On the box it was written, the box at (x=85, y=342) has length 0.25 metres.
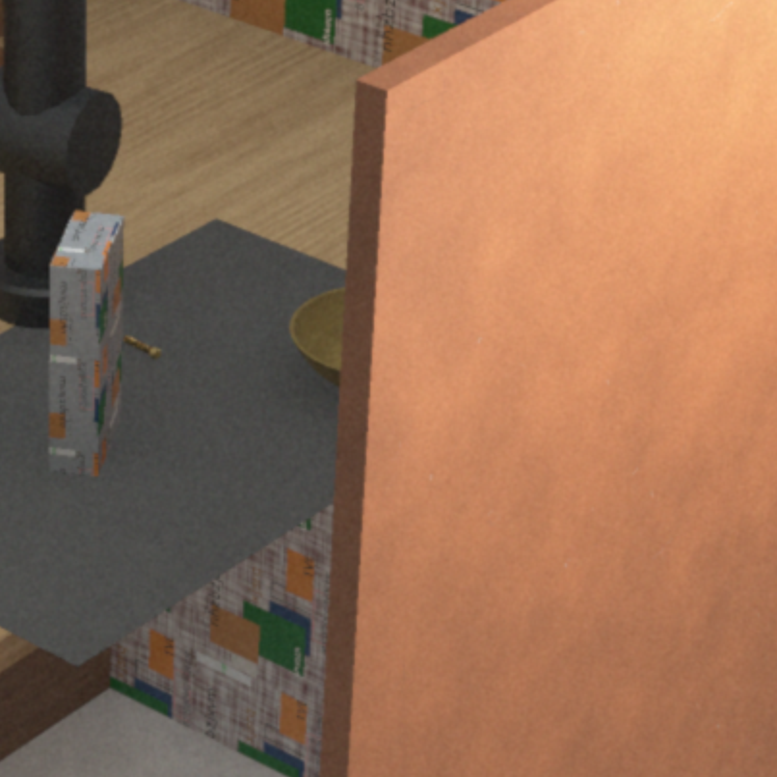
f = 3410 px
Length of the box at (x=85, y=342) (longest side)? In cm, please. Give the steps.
Real size ≈ 25.0 cm (from the question)
So the length is 25.0 cm.
